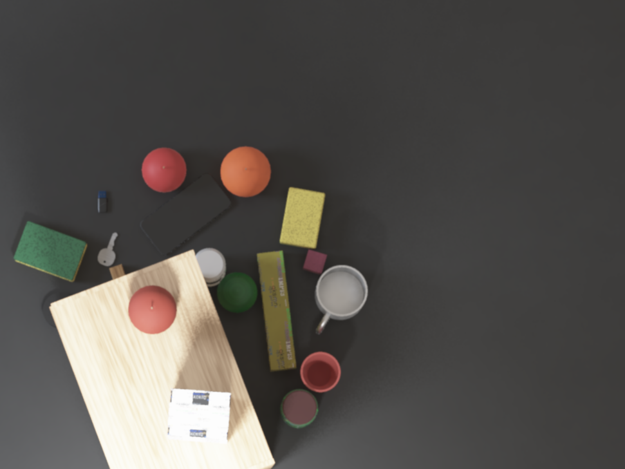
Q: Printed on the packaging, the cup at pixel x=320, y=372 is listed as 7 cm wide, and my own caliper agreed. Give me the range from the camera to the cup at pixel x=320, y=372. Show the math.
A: Actual size ≈ 7.0 cm (as stated)
Opposite edges: (300, 372), (340, 372)
Apparent size = 340 - 300 = 40 px
Focal length ≈ 3450 px
Depth = focal length · actual size / apparent size = 3450 · 7.0 / 40 = 603.8 cm
